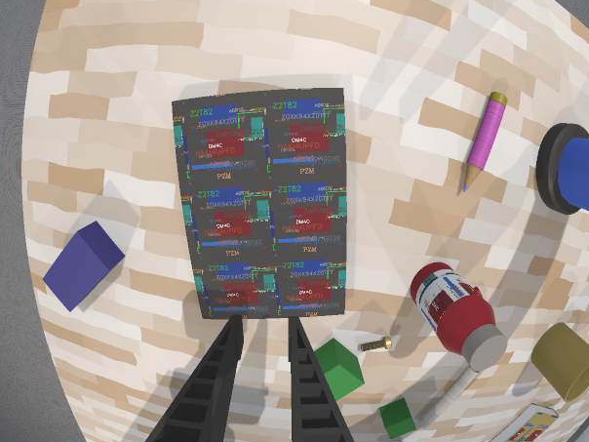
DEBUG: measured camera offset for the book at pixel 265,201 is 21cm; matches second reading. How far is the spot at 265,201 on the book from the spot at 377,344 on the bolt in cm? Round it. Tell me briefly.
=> It comes to 16cm.
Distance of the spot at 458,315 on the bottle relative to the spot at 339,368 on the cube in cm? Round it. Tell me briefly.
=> 10cm
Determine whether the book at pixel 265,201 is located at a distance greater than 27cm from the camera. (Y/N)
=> N.
